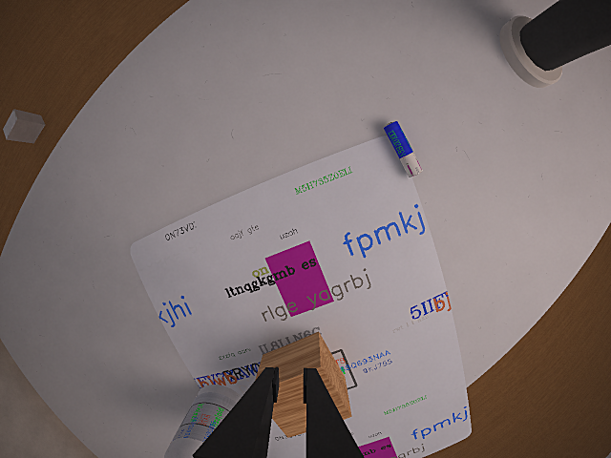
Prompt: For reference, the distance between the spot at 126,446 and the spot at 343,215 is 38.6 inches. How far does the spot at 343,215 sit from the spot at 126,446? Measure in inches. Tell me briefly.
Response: The spot at 126,446 and the spot at 343,215 are 38.6 inches apart.

